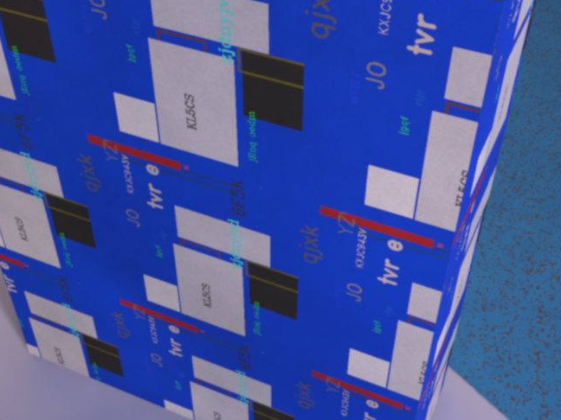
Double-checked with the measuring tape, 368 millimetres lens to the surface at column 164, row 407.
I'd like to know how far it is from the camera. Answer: 368 millimetres
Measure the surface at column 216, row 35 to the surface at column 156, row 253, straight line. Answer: approximately 100 millimetres
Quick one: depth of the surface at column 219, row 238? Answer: approximately 276 millimetres
